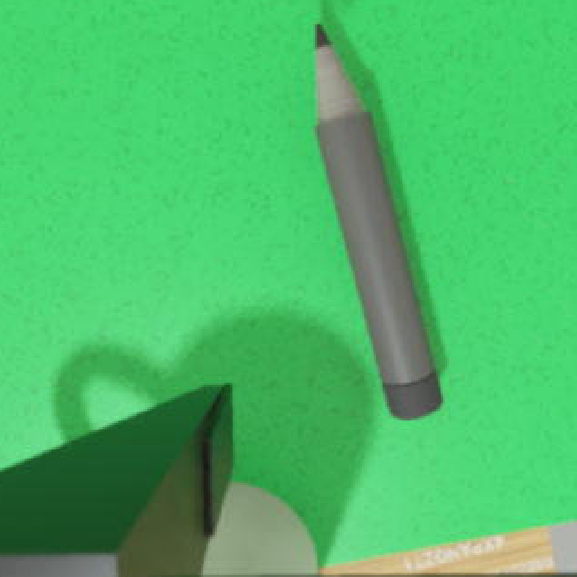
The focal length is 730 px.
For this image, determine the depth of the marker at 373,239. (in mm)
222 mm
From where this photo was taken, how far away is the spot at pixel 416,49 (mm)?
228 mm
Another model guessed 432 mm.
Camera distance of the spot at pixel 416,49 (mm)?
228 mm
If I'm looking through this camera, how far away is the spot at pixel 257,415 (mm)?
253 mm
